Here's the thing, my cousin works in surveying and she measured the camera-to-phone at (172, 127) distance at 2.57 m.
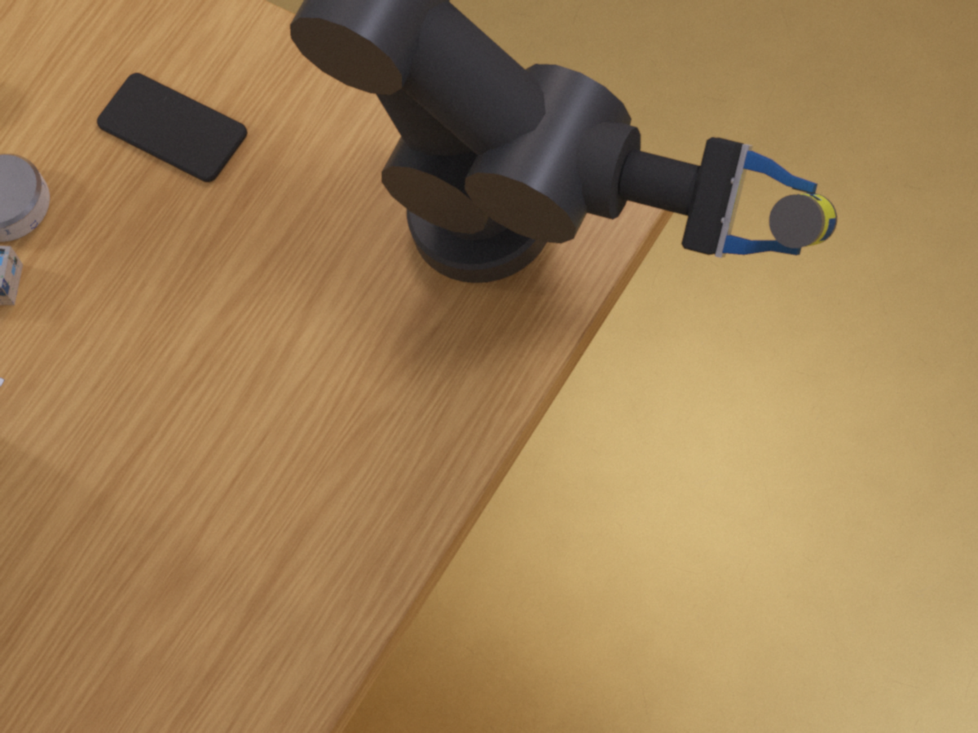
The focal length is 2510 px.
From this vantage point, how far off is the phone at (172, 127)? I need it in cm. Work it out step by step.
Depth = 257.0 cm (as stated)
Answer: 257.0 cm
